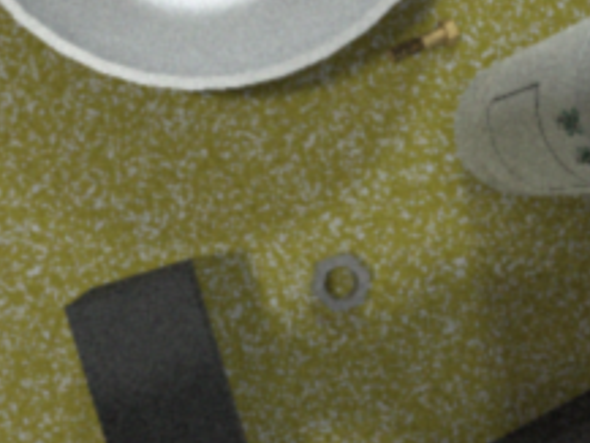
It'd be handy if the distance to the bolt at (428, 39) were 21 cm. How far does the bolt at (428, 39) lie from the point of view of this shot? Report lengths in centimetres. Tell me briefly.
Roughly 24.4 centimeters.
